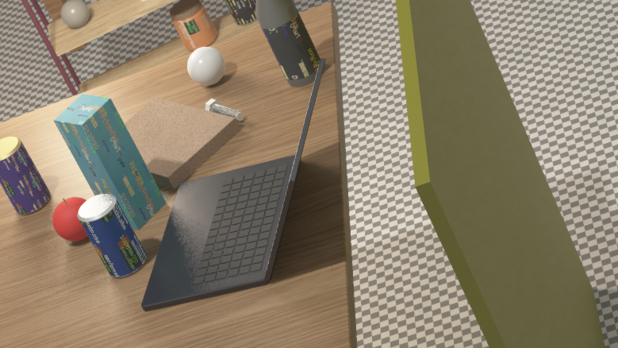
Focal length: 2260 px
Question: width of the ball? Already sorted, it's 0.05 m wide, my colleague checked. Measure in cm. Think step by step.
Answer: Physical size = 5.0 cm (your figure)
There's nothing to calculate: the width is 5.0 cm.
